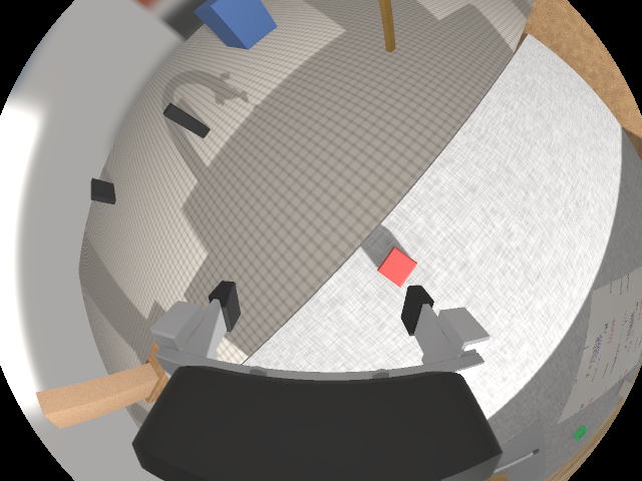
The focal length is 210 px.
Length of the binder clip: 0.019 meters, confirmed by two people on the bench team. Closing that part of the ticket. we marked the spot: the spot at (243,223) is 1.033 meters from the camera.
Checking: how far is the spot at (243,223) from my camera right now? 1.033 meters.
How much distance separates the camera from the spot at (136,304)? 1.378 meters.
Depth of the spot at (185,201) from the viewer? 1.205 meters.
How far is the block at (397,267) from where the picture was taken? 0.161 meters.
